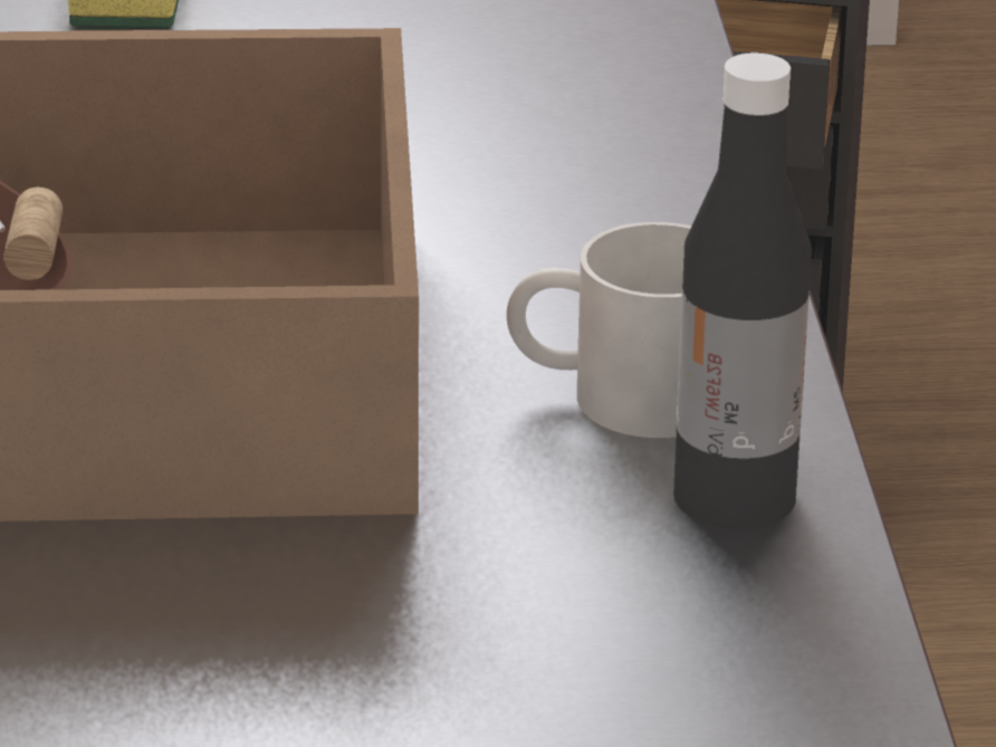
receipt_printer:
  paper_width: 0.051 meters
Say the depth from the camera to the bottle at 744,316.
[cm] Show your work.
Actual size ≈ 23.6 cm
Edges: (734, 528), (757, 53)
Size in the image = sqrt((757 - 734)^2 + (528 - 53)^2) = 476 px
Focal length ≈ 3580 px
Distance from the camera = focal length * actual size / size in the image = 3580 * 23.6 / 476 = 177.5 cm
